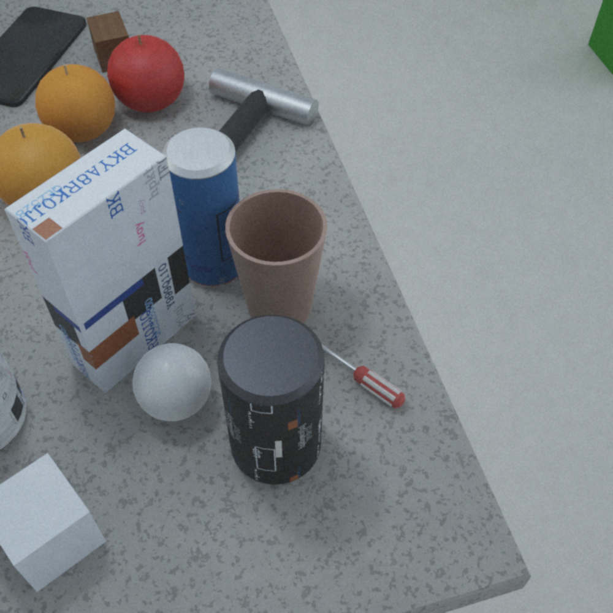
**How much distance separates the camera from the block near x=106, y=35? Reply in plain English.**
Somewhere near 816 mm.

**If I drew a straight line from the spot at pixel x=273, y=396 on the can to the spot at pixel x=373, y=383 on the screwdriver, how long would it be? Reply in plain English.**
About 149 mm.

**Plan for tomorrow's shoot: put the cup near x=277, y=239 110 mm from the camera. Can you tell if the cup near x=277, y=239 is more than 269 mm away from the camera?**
yes

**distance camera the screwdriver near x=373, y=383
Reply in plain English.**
Around 602 mm.

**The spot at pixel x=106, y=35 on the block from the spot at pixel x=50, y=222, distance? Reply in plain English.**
I get 411 mm.

